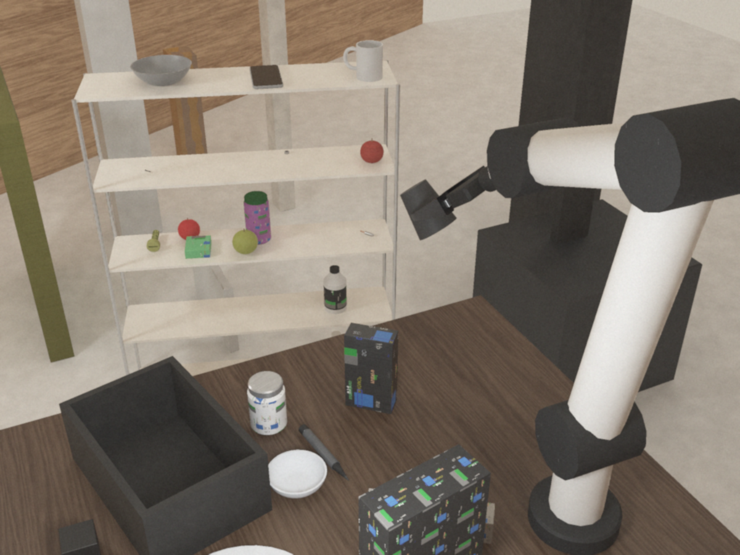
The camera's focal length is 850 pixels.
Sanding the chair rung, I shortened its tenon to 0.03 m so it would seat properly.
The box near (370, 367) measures 0.09 m across.
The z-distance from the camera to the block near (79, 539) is 1.21 m.
